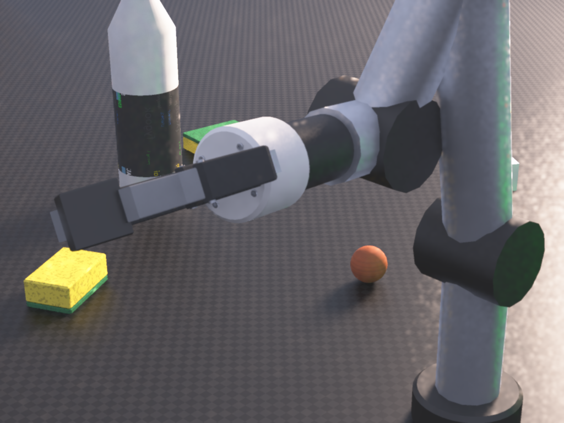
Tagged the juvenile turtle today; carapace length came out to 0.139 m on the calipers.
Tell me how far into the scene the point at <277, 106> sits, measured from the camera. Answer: Along the camera's viewing axis, the point at <277, 106> is 1.782 m out.
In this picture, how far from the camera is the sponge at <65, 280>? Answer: The sponge at <65, 280> has a depth from the camera of 1.135 m.
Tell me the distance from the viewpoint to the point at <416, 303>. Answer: Measured from the camera, the point at <416, 303> is 1.152 m away.
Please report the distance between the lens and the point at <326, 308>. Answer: The point at <326, 308> is at a depth of 1.143 m.
